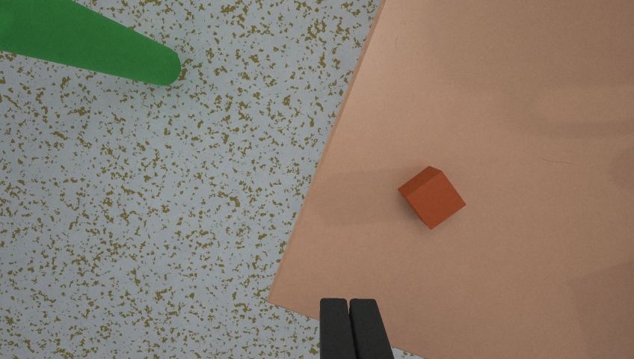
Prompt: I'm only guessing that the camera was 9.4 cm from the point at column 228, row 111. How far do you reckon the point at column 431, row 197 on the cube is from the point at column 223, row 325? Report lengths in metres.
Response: Around 0.881 meters.

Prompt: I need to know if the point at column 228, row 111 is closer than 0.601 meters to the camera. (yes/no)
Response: No

